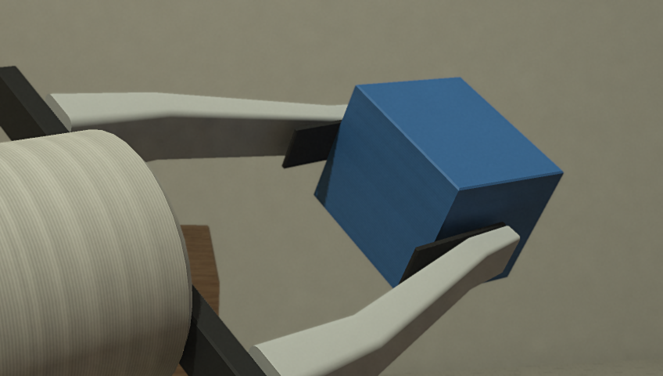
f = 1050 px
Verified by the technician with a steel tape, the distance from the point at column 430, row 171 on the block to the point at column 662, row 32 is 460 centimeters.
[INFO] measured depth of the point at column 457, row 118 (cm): 38
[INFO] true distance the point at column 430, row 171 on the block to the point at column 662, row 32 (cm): 460
